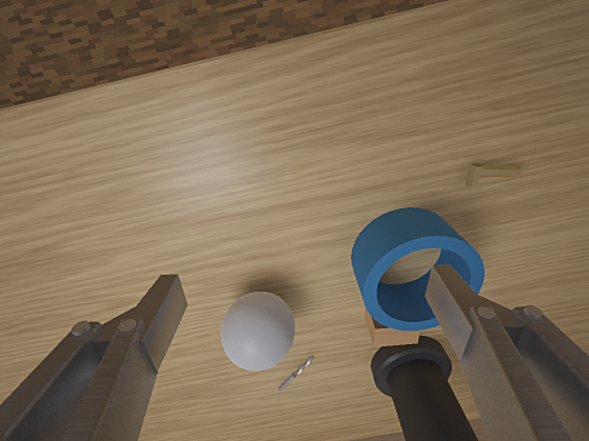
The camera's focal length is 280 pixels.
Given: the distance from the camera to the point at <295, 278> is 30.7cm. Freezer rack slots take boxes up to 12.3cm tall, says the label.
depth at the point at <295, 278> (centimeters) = 30.7
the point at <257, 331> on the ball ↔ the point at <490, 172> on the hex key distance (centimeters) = 24.9
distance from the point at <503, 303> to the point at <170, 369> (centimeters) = 41.7
